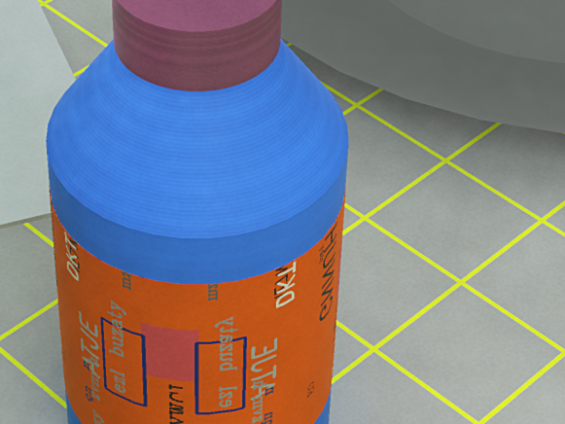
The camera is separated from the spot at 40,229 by 426 mm.
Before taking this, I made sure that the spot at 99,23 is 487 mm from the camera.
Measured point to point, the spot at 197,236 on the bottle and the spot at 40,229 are 124 mm apart.
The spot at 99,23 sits 487 mm from the camera.
